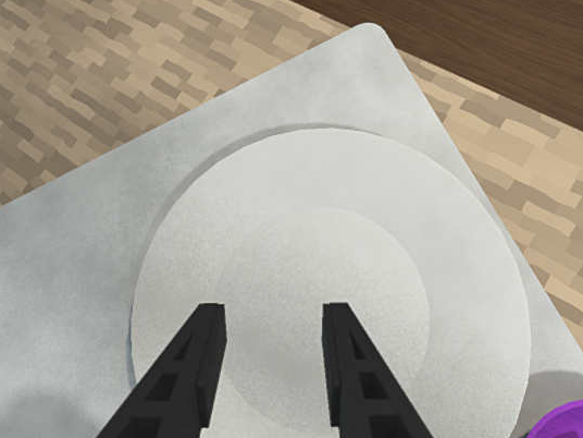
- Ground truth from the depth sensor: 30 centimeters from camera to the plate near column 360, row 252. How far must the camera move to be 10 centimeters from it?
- Going by the figure you gave, it's 20 centimeters.
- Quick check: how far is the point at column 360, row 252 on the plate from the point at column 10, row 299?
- It comes to 30.1 centimeters.
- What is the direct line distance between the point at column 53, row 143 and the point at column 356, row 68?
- Straight line: 28.7 centimeters.
